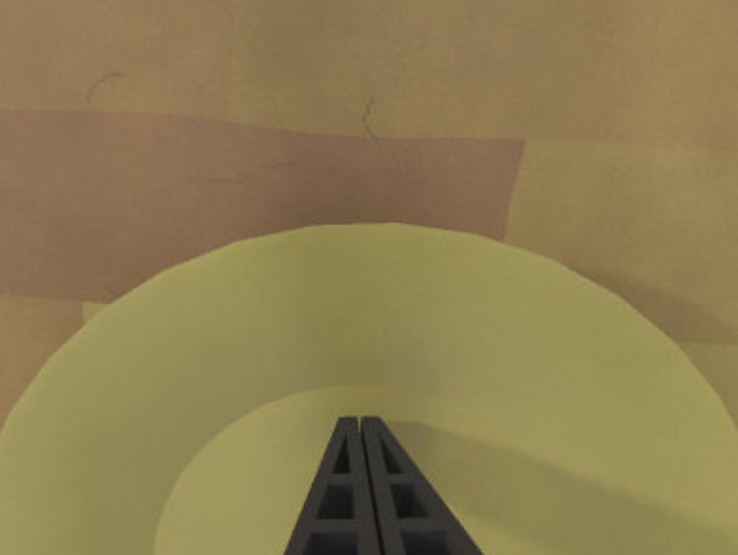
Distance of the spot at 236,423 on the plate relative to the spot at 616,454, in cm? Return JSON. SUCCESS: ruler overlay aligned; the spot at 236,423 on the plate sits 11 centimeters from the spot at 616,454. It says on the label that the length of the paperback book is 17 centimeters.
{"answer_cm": 11}

